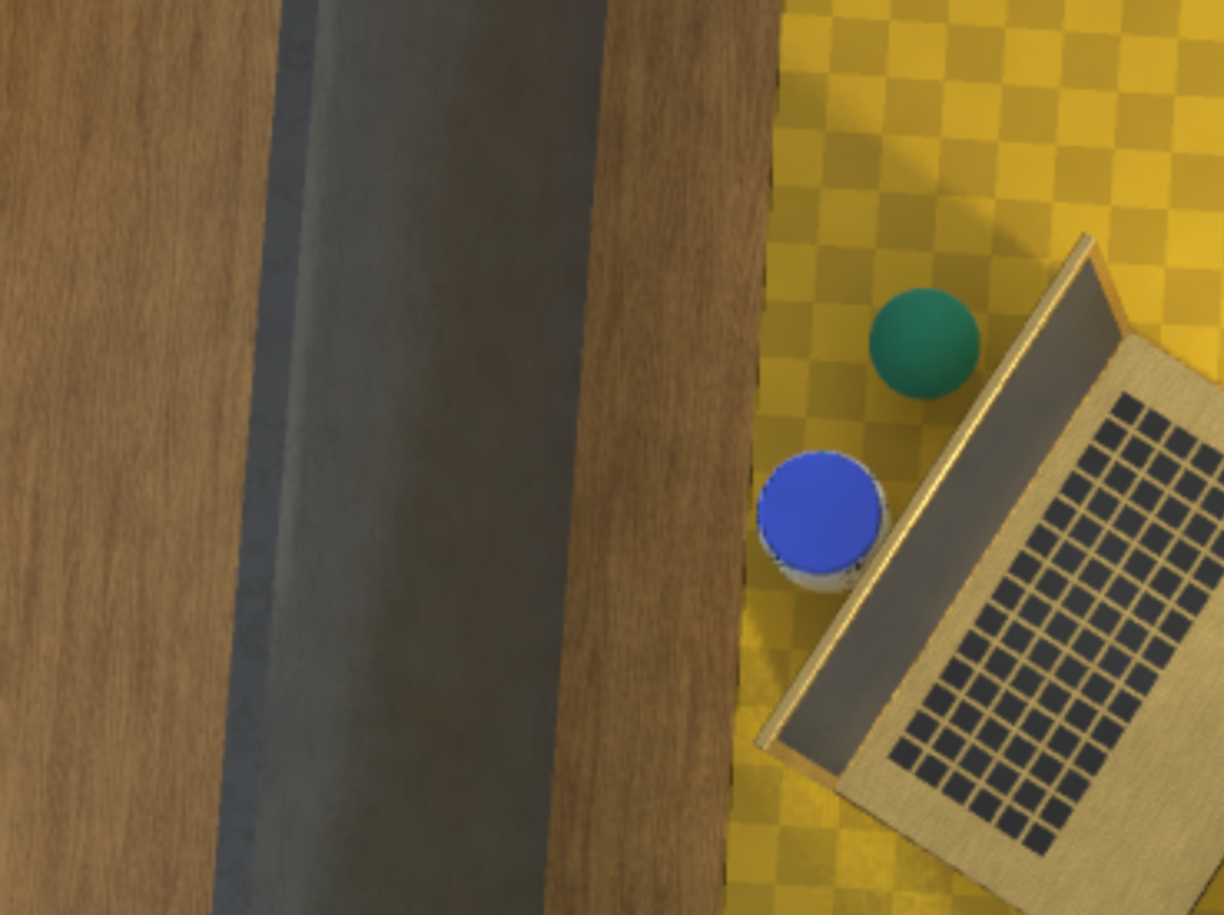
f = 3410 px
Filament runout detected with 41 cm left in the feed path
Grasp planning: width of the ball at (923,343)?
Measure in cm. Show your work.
Depth ≈ 201.3 cm
Endpoints: (885, 305), (963, 382)
Size in pixels = sqrt((963 - 885)^2 + (382 - 305)^2) = 110 px
True size = depth * size in pixels / focal length = 201.3 * 110 / 3410 = 6.5 cm
